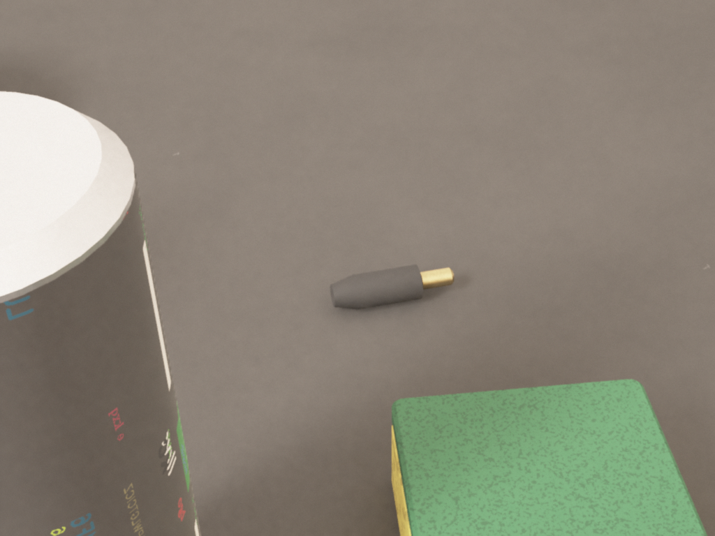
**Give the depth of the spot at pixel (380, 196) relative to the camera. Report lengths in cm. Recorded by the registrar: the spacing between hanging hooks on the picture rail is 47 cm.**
37.6

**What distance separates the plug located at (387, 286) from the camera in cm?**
32.3

